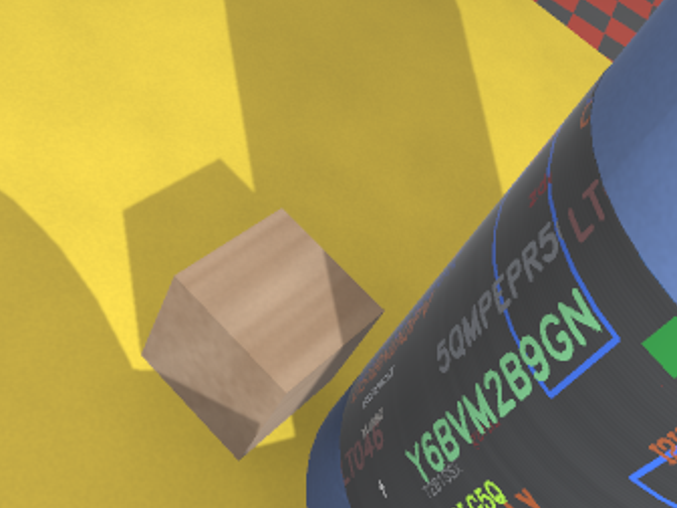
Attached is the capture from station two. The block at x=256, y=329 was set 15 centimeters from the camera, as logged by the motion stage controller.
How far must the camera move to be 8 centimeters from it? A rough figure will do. That would be 7 centimeters.
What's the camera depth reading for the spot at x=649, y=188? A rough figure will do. The camera is separated from the spot at x=649, y=188 by 9 centimeters.
